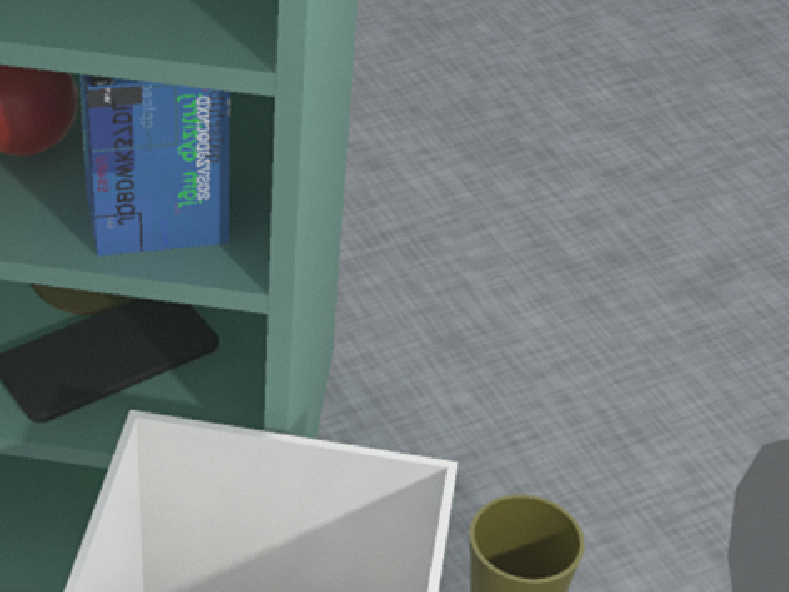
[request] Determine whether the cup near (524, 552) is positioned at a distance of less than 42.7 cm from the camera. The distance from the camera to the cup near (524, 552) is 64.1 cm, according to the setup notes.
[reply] No.
